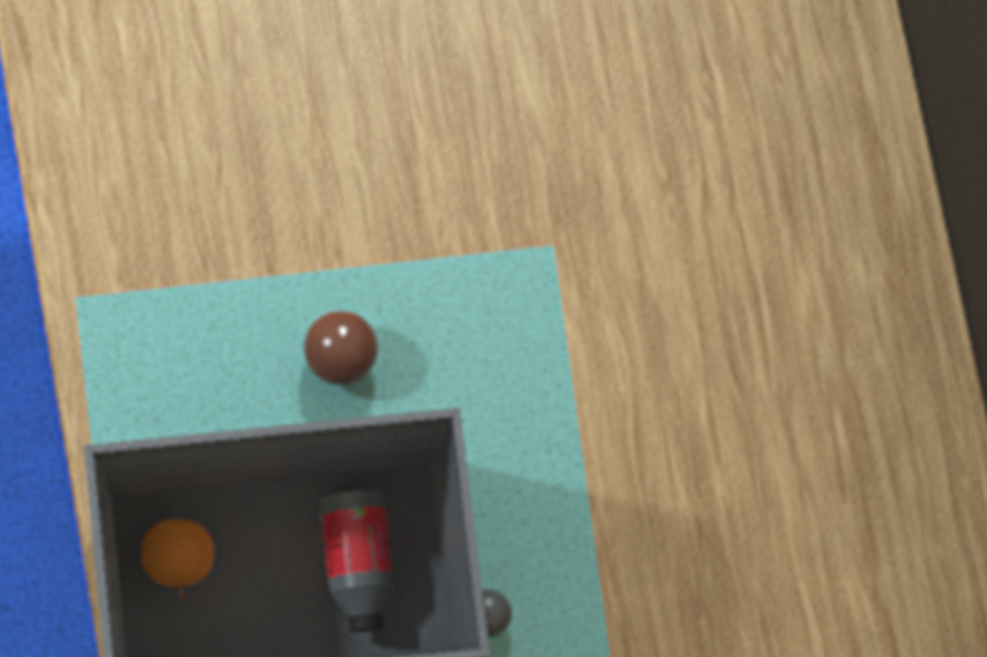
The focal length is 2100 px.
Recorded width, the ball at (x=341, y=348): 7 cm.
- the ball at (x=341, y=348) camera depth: 209 cm
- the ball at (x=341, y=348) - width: 7 cm
